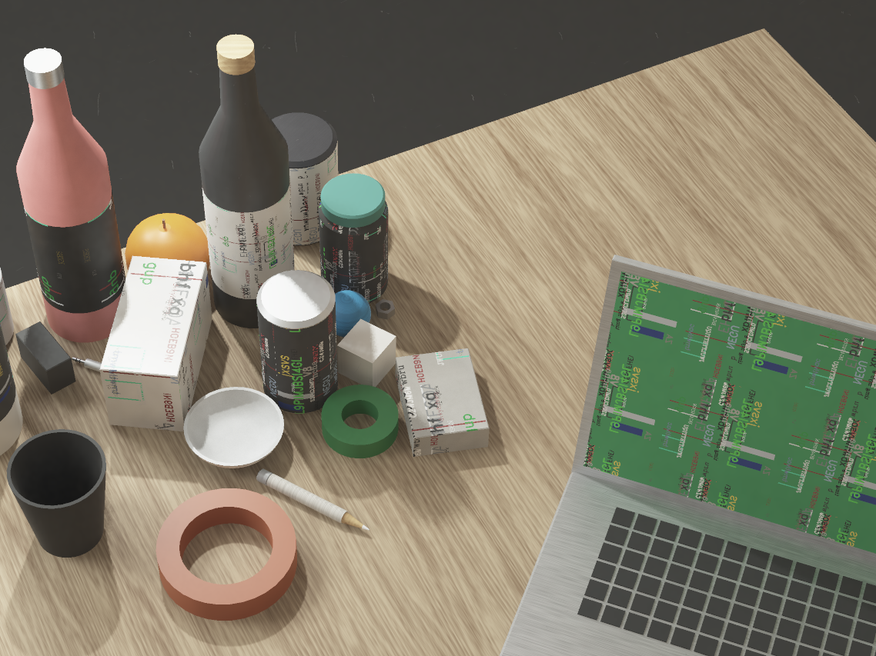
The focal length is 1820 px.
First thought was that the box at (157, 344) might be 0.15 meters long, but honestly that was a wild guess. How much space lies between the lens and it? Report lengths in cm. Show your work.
Real span: about 15.2 cm
Endpoints: (136, 426), (176, 259)
Span in the image = sqrt((176 - 136)^2 + (426 - 259)^2) = 172 px
Depth = focal length * real span / span in the image = 1820 * 15.2 / 172 = 160.8 cm
